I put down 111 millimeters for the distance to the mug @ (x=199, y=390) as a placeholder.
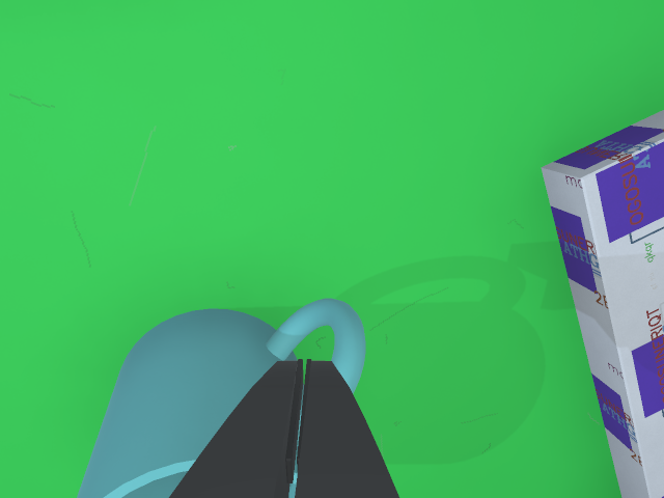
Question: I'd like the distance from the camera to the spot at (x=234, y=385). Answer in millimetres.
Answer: 162 millimeters.

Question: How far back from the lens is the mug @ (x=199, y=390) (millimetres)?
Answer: 156 millimeters.

